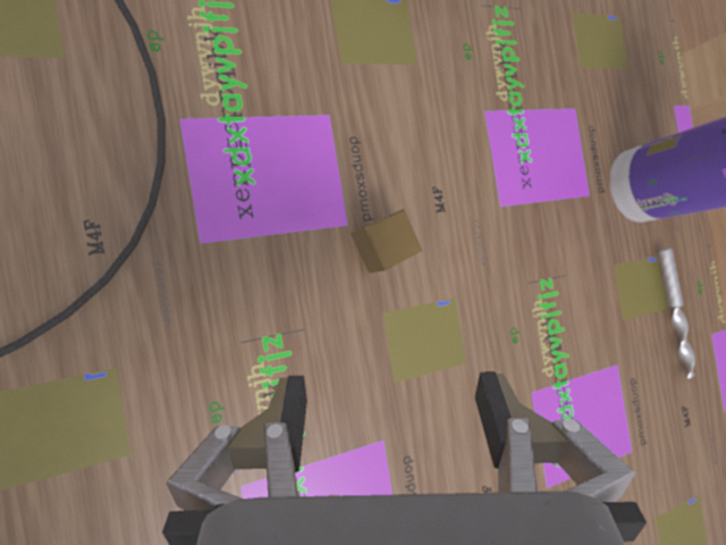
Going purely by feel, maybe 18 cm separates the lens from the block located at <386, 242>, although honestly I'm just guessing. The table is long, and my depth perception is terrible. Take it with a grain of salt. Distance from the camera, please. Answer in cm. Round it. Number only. 23
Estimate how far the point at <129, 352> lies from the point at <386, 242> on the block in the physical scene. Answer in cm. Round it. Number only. 13
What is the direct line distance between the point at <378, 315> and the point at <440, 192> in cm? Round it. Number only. 9
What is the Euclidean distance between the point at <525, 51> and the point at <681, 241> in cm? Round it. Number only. 19
